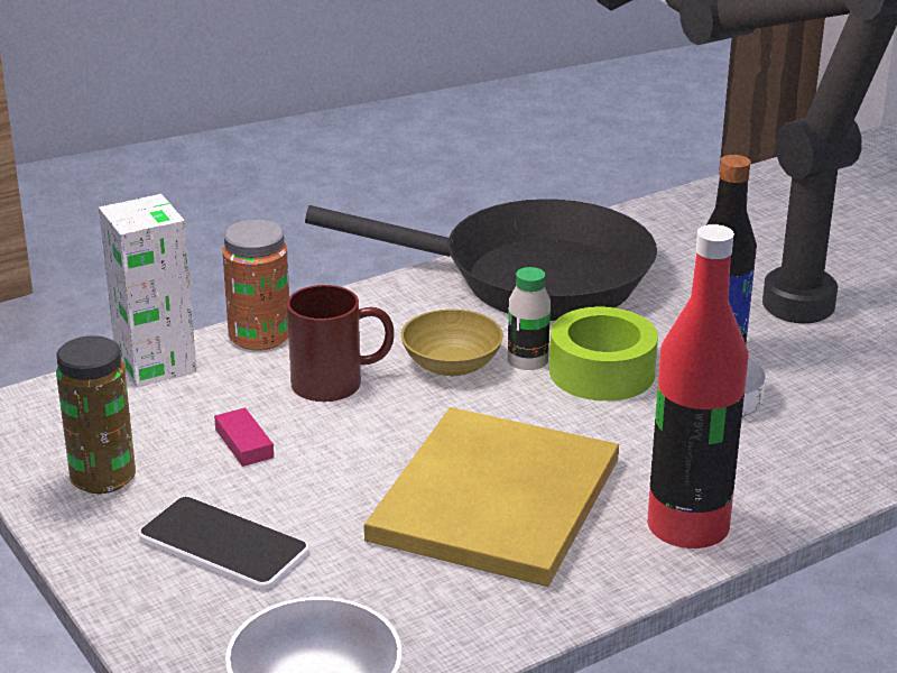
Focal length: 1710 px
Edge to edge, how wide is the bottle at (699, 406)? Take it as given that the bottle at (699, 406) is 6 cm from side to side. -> In reality, the bottle at (699, 406) is 6 cm wide.
